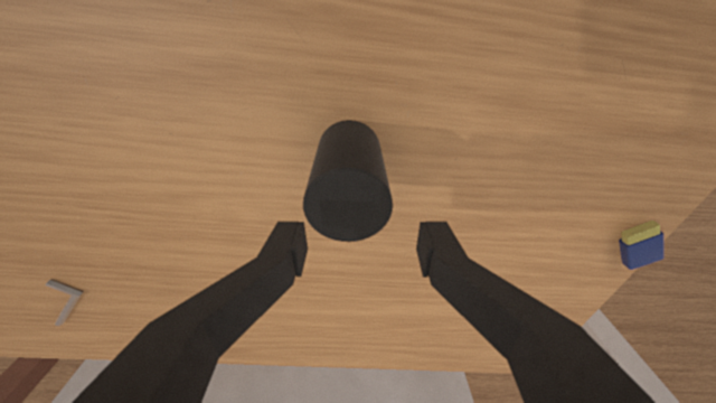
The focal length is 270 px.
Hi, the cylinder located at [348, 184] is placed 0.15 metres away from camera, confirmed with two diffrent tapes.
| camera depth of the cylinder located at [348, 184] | 0.15 metres |
